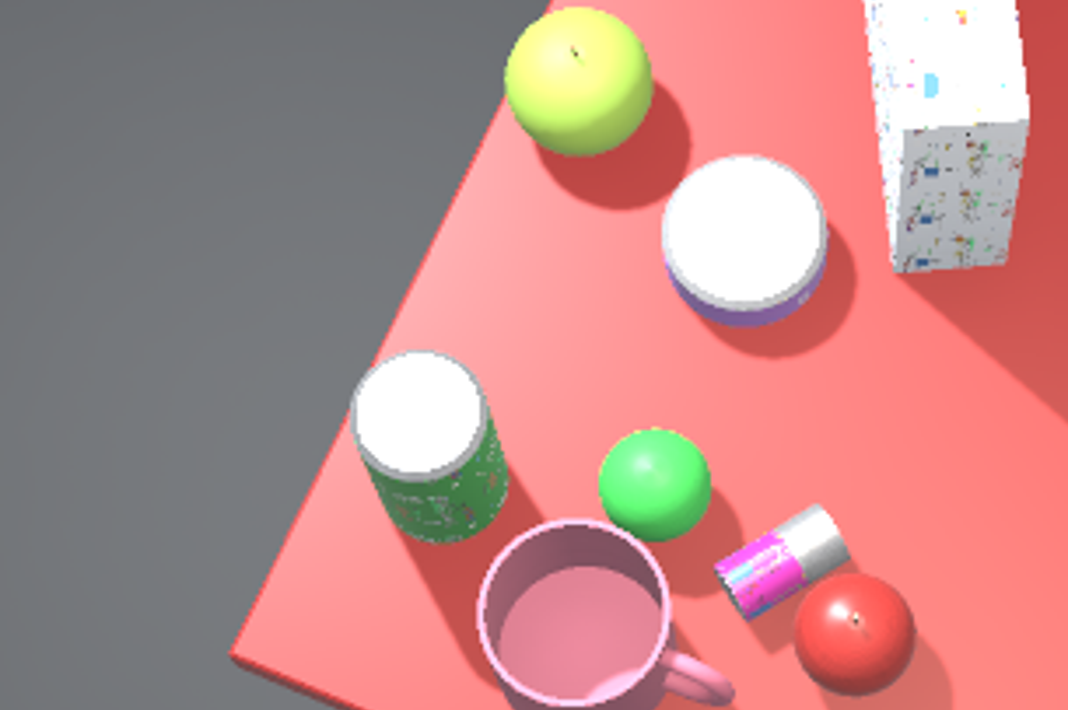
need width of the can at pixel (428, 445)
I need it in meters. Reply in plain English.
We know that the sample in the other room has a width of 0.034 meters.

Close to 0.06 meters.

